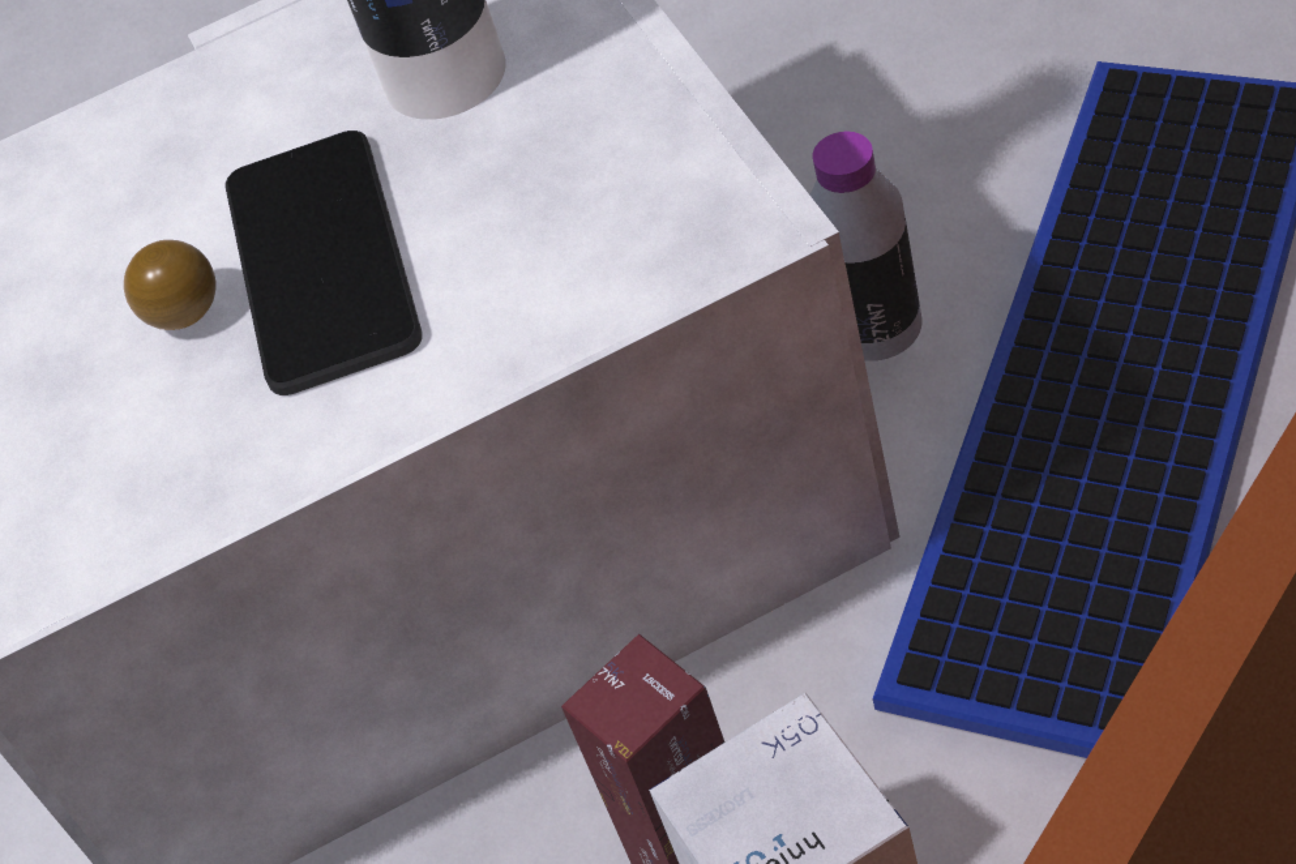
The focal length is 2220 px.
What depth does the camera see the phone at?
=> 97.8 centimetres
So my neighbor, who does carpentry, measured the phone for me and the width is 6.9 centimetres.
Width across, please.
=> 6.9 centimetres
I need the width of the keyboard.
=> 13.3 centimetres
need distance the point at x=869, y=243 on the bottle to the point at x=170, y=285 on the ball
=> 35.7 centimetres
